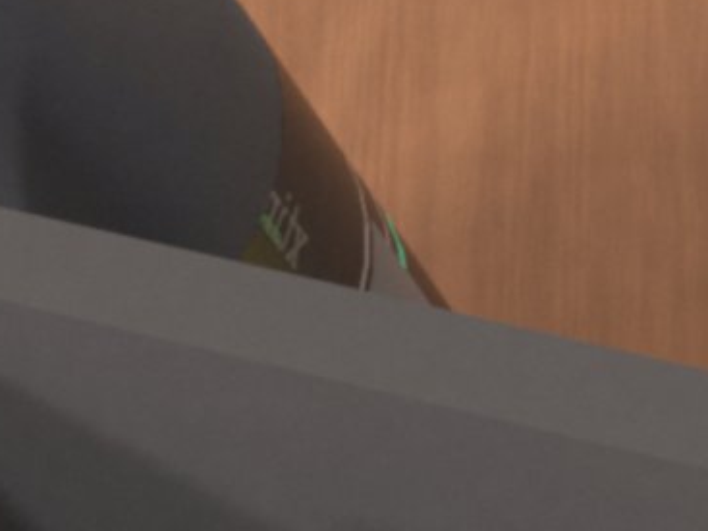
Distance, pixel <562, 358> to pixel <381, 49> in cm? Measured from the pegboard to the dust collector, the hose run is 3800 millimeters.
30.6 centimetres
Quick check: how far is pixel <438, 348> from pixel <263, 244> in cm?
13.9 centimetres
